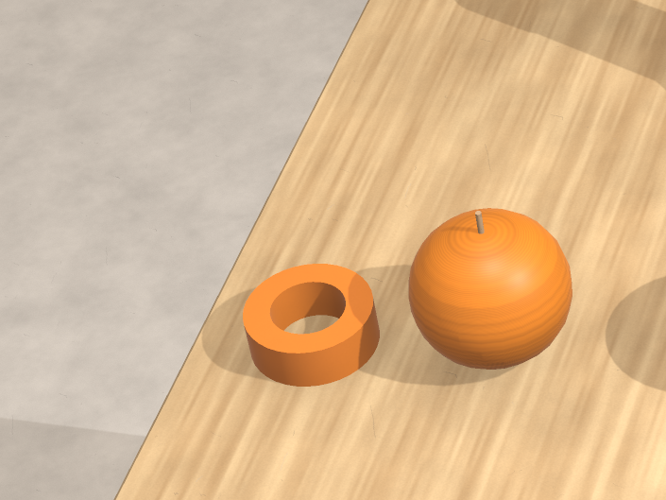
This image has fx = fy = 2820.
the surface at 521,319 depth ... 44 inches
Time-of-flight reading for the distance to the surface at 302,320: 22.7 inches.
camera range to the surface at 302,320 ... 22.7 inches
